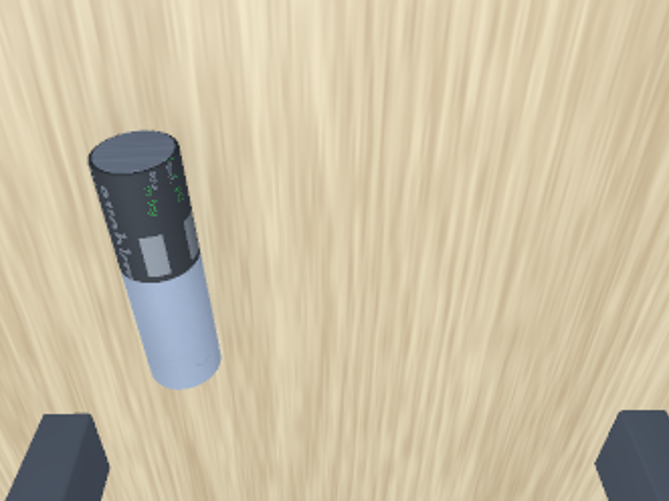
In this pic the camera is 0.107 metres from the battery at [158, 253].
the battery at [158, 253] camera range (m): 0.107
